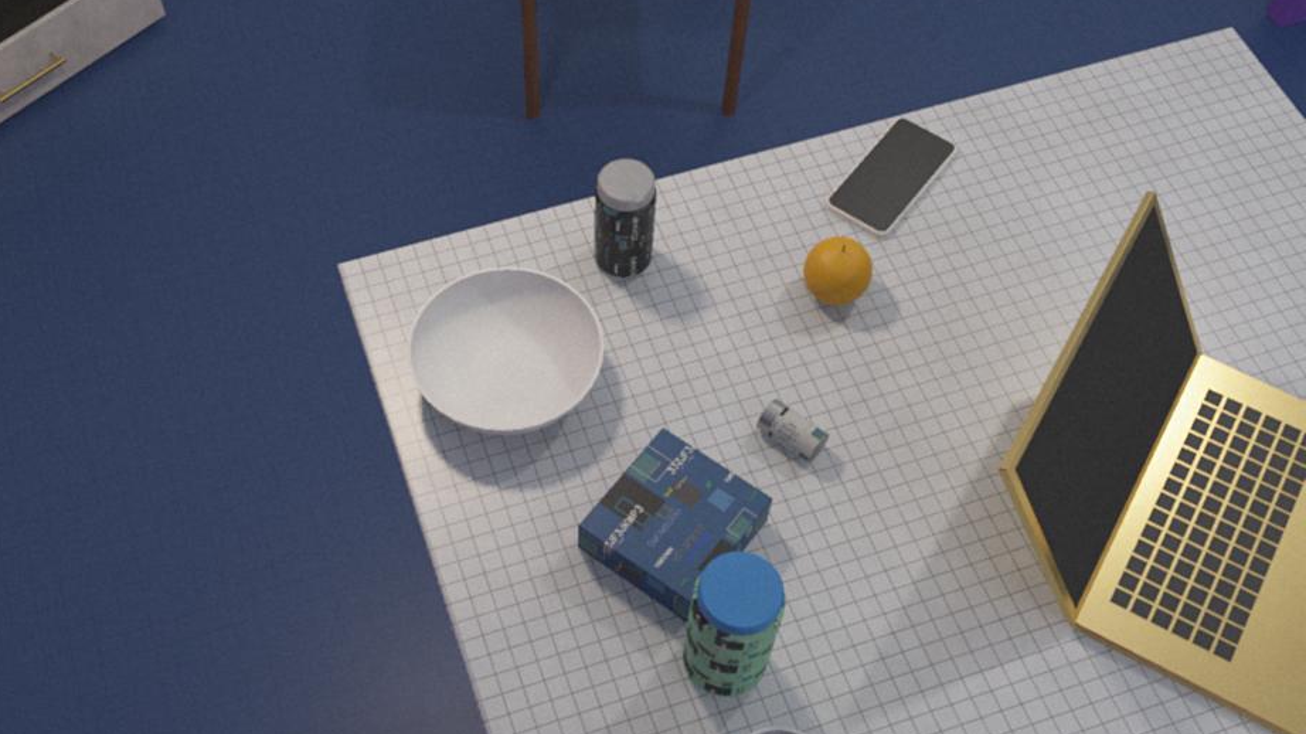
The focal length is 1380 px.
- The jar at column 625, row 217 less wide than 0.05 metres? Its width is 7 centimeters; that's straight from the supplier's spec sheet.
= No.
